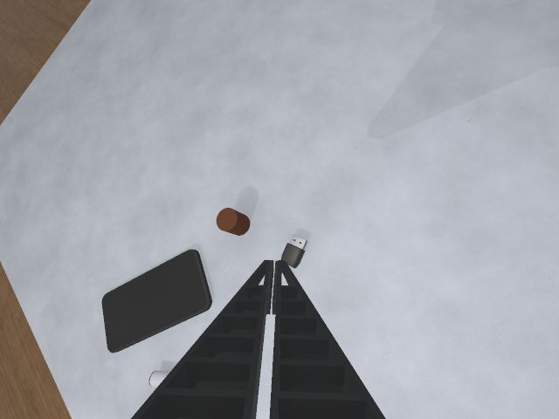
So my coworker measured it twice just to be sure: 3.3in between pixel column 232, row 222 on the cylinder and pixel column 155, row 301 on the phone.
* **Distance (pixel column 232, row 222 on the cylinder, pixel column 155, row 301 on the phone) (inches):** 3.3
